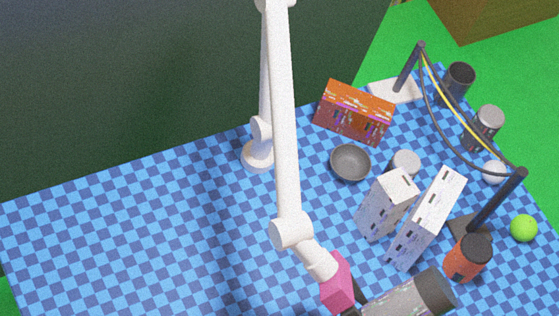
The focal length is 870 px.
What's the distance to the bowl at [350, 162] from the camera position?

6.5 ft

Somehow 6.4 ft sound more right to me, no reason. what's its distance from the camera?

6.5 ft

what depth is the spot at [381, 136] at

6.4 ft

